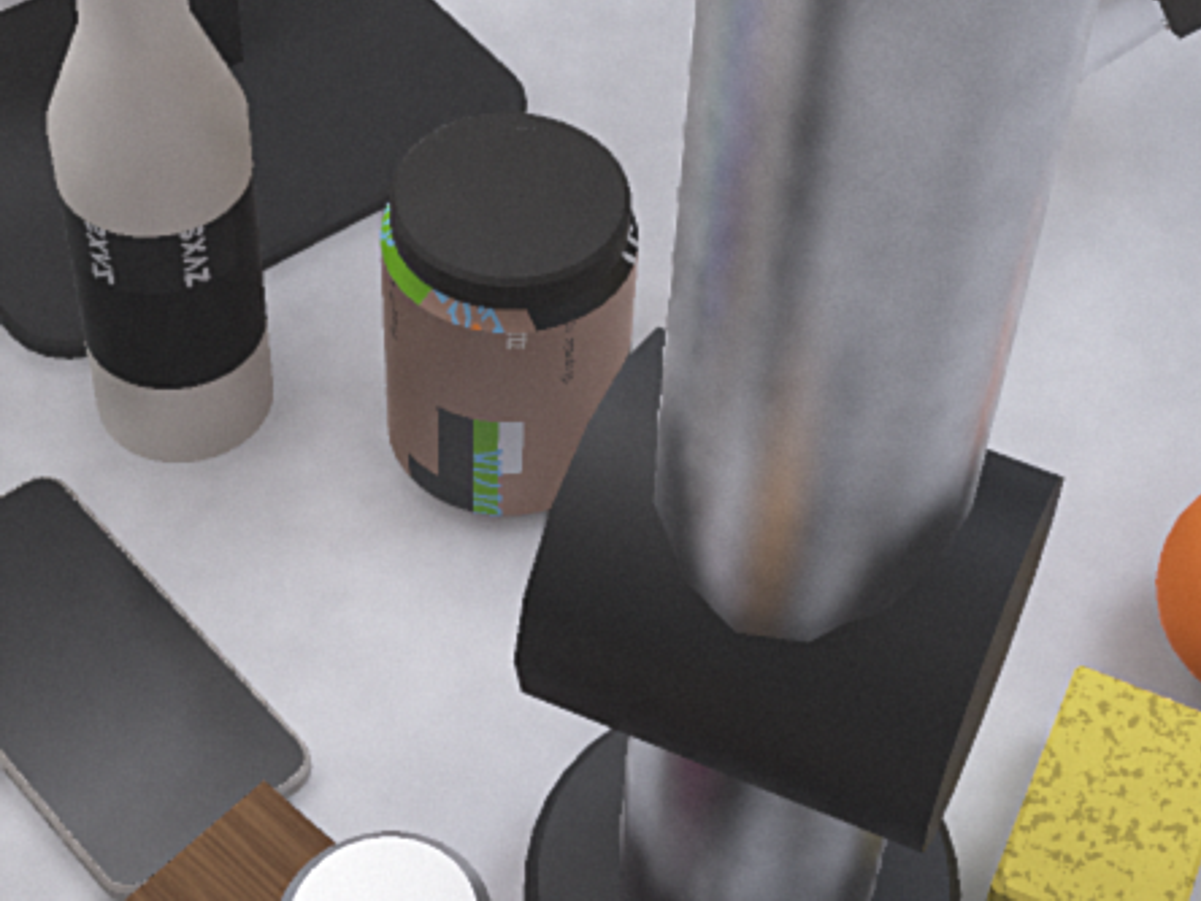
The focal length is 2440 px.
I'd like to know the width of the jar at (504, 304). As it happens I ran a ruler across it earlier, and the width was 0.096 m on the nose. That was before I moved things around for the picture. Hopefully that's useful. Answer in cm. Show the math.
True size: about 9.6 cm, as given
Answer: 9.6 cm
